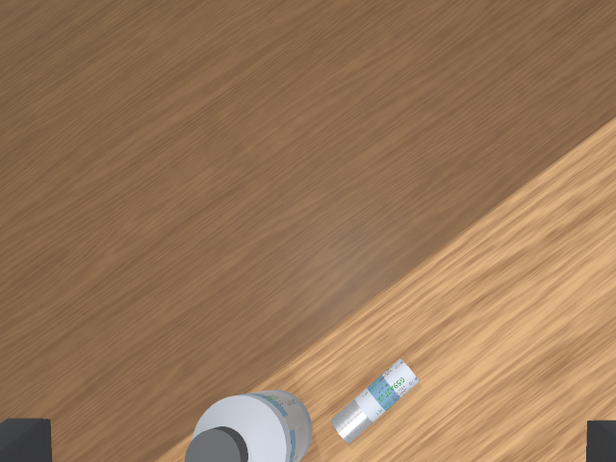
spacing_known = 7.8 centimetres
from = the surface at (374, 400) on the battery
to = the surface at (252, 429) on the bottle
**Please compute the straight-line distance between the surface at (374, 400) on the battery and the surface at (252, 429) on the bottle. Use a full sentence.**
The vector from the surface at (374, 400) on the battery to the surface at (252, 429) on the bottle has a length of 7.8 centimetres.

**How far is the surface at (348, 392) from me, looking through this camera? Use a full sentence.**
The distance from the camera to the surface at (348, 392) is 24.7 centimetres.

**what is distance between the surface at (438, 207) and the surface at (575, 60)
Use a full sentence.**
The direct distance between the surface at (438, 207) and the surface at (575, 60) works out to 35.3 centimetres.

